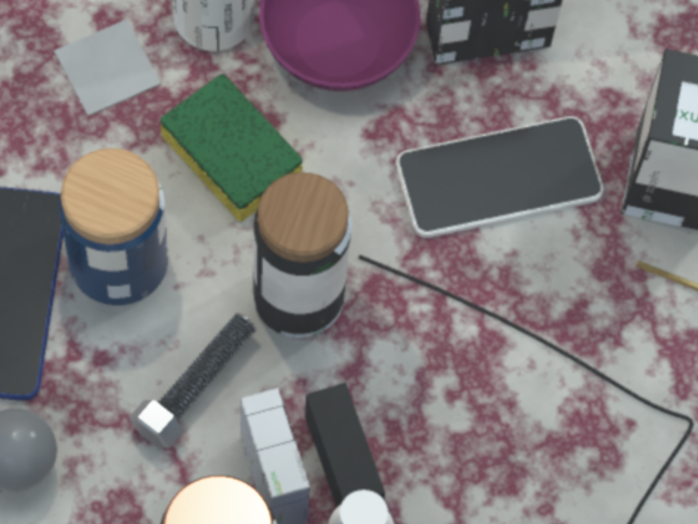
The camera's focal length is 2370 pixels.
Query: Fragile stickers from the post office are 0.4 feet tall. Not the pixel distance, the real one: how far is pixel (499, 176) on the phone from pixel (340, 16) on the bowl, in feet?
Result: around 0.6 feet
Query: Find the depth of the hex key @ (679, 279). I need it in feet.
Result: around 5.6 feet
